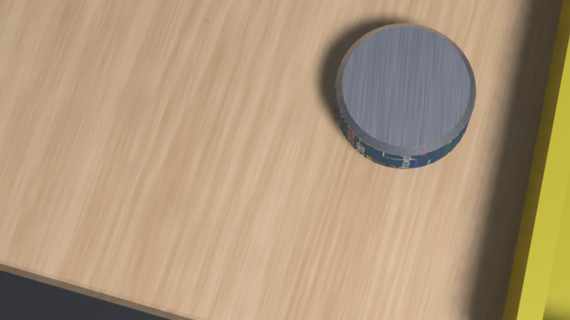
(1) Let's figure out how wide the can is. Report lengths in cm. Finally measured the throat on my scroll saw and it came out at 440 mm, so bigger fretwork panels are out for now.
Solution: 8.4
